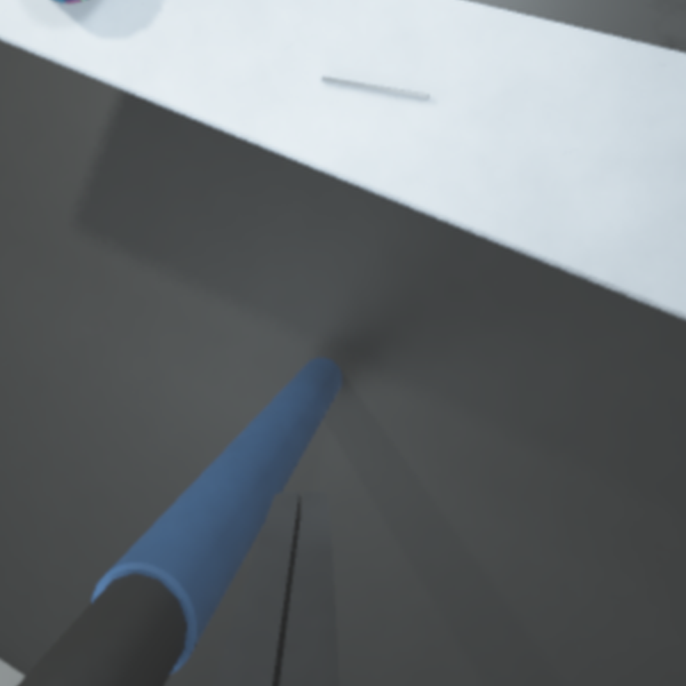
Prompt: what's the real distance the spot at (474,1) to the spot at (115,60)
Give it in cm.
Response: The 3D distance between the spot at (474,1) and the spot at (115,60) comes to 28 centimetres.

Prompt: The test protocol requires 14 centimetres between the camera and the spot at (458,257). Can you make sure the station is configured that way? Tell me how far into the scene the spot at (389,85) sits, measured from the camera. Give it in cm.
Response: The spot at (389,85) is at a depth of 31.2 centimetres.

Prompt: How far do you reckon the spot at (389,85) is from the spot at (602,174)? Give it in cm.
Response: The straight-line distance between the spot at (389,85) and the spot at (602,174) is 15.8 centimetres.

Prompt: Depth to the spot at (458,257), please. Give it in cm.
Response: The camera is separated from the spot at (458,257) by 96 centimetres.

